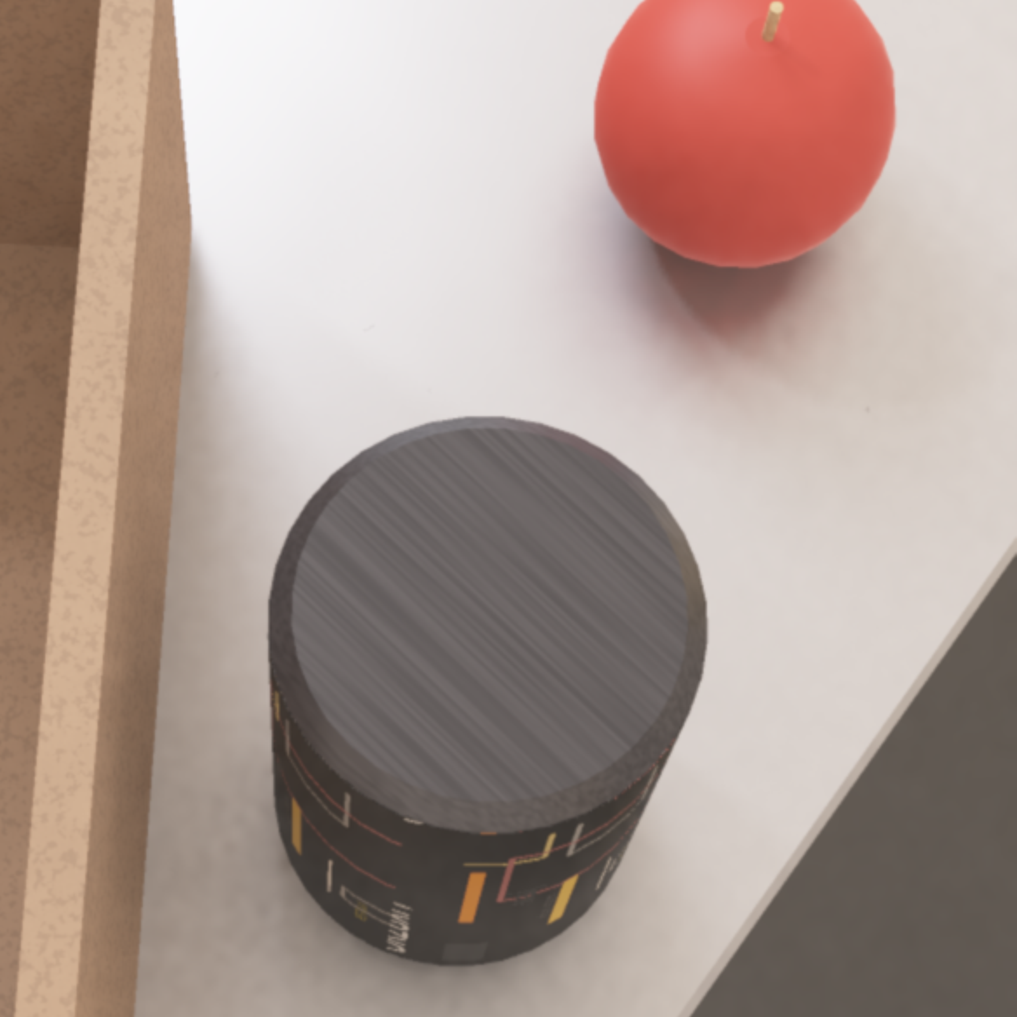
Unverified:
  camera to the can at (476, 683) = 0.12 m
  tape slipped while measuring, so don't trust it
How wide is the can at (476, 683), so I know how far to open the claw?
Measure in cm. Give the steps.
Distance from the camera ≈ 43.2 cm
Edge pixels: (270, 691), (695, 691)
Apparent size = 695 - 270 = 425 px
Focal length ≈ 2590 px
True size = distance from the camera * apparent size / focal length = 43.2 * 425 / 2590 = 7.1 cm
